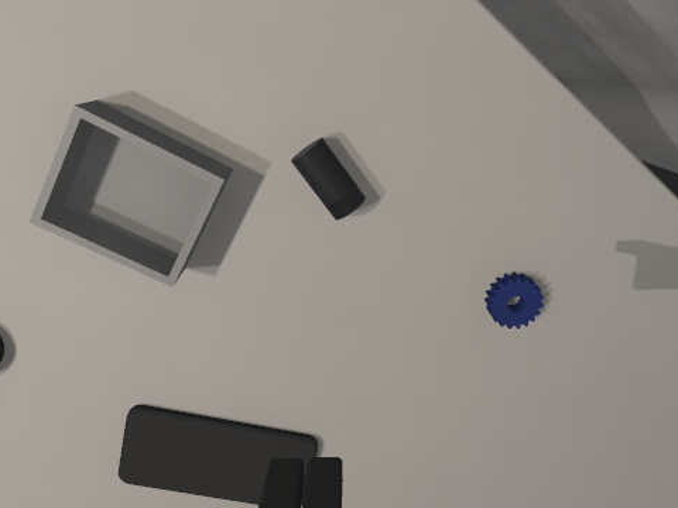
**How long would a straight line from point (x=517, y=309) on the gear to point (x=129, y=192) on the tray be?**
Around 11.4 inches

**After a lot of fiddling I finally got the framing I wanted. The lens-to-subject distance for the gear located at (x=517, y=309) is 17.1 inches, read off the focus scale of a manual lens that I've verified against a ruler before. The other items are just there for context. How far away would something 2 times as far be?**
34.2 inches

